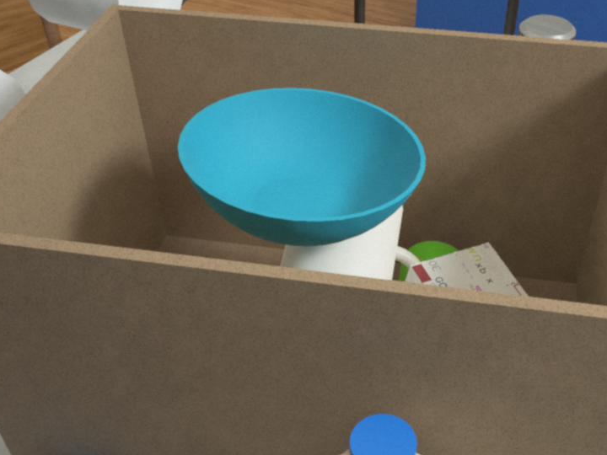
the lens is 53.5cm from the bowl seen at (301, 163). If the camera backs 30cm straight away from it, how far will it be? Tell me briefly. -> It works out to 83.5cm.
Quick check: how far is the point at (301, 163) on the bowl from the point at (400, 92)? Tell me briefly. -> Straight line: 9.4cm.
